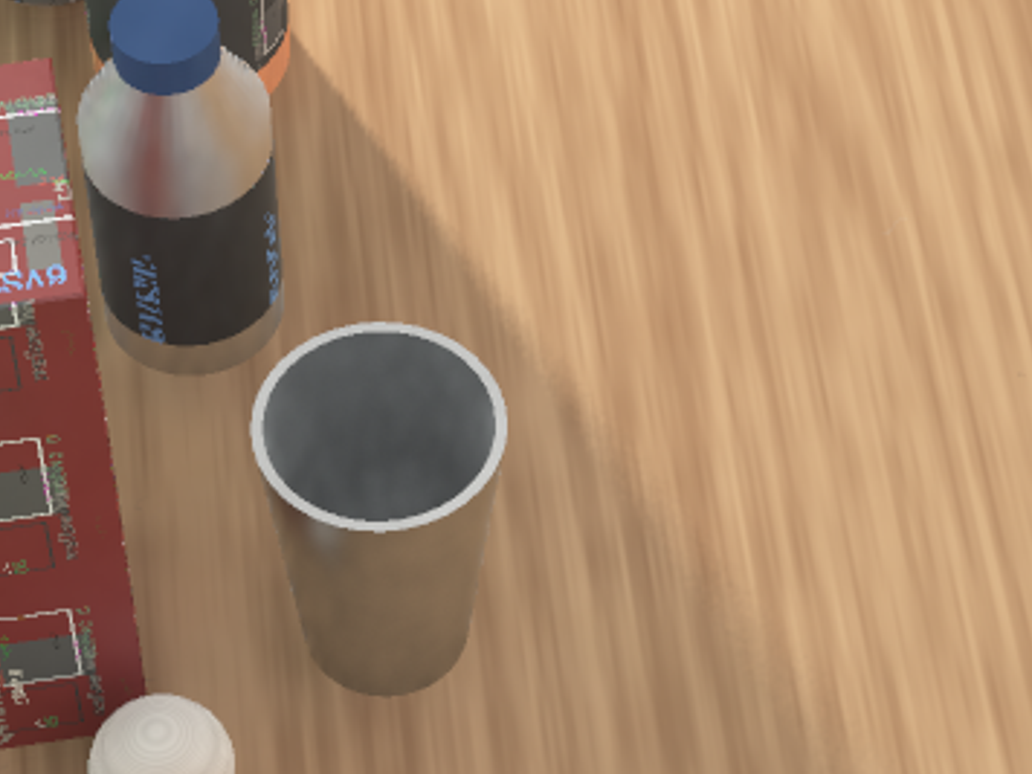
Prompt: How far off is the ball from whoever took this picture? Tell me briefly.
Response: About 35.5 inches from the camera.

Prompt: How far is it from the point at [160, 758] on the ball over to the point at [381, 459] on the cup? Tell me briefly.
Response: About 4.2 inches.

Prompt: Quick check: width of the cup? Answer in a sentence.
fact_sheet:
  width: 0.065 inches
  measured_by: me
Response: I think there's been a mix-up: it looks like 2.3 inches, not 0.065 inches.

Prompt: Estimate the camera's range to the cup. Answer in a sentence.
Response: The cup sits about 37 inches away.

